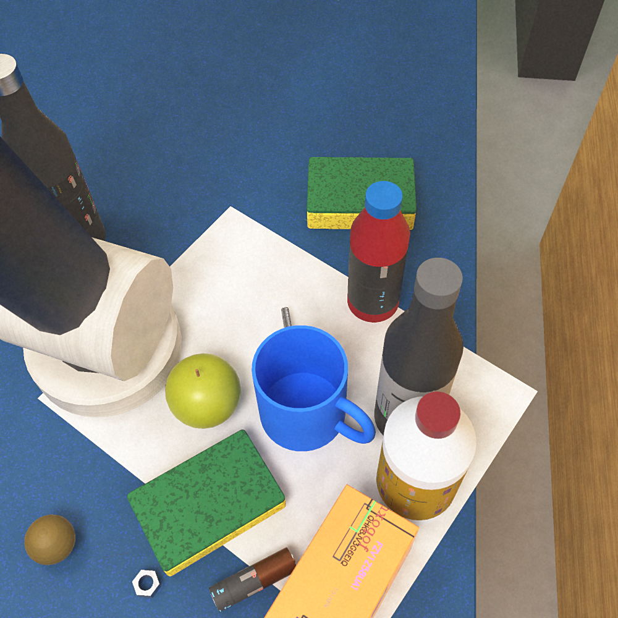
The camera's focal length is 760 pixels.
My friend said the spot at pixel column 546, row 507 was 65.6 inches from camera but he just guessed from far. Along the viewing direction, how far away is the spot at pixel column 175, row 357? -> 28 inches.
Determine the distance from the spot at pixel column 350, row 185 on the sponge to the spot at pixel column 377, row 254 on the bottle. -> 6.6 inches.
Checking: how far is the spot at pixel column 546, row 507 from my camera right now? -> 58.2 inches.
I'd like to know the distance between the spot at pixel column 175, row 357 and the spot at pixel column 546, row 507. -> 40.3 inches.
